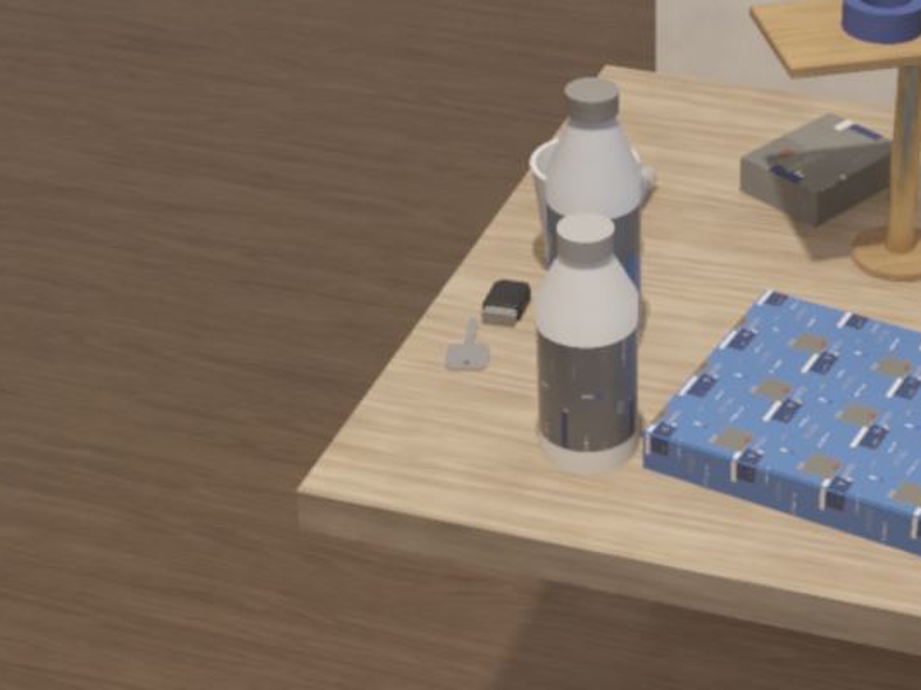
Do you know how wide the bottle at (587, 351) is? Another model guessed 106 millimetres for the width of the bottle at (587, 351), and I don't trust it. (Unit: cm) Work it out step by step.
Depth: about 109.0 cm
Edges: (537, 343), (637, 343)
Size in the image = 637 - 537 = 100 px
Focal length: about 2060 px
True size = depth * size in the image / focal length = 109.0 * 100 / 2060 = 5.3 cm
